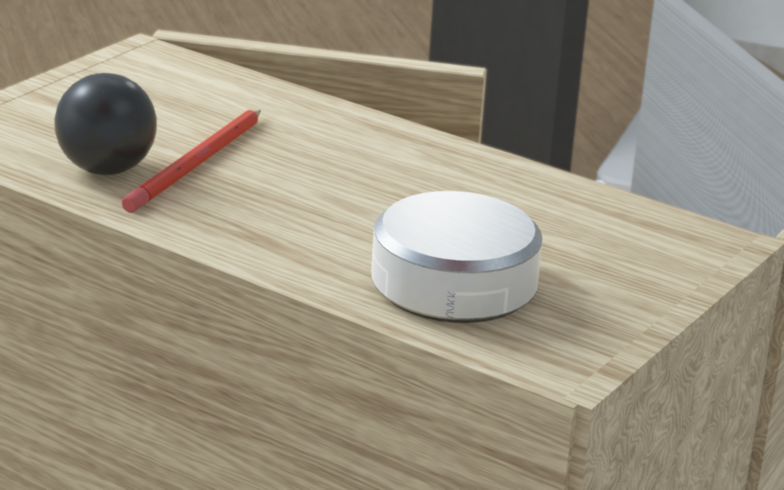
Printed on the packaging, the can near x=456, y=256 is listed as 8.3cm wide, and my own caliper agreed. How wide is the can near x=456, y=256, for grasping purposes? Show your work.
Real size = 8.3 cm (as stated)
There's nothing to calculate: the width is 8.3 cm.
